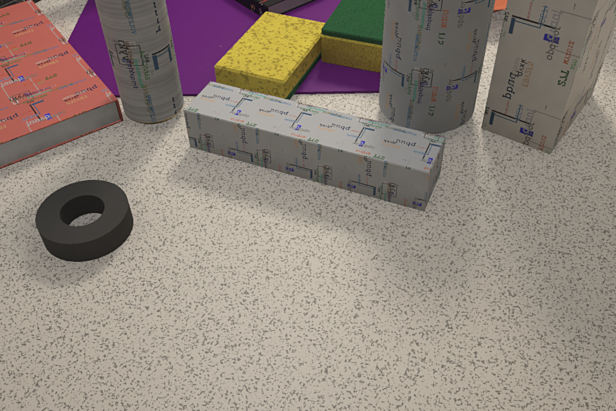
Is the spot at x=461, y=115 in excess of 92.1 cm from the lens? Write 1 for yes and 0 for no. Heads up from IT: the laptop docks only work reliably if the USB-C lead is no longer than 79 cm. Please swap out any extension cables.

0

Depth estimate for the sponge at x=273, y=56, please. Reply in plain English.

The sponge at x=273, y=56 has a depth from the camera of 60.4 cm.

